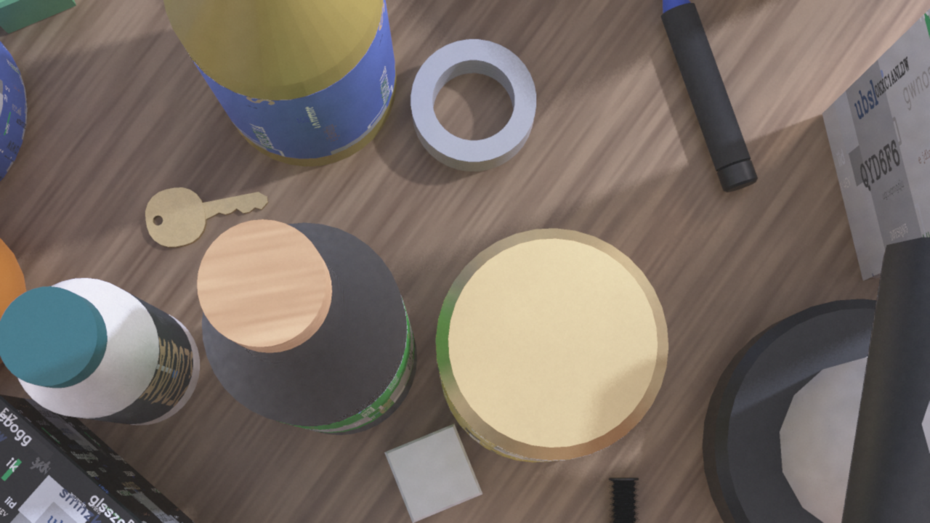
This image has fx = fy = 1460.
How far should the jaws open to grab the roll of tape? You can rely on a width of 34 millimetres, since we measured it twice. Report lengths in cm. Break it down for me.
True span = 3.4 cm (from the question)
There's nothing to calculate: the width is 3.4 cm.
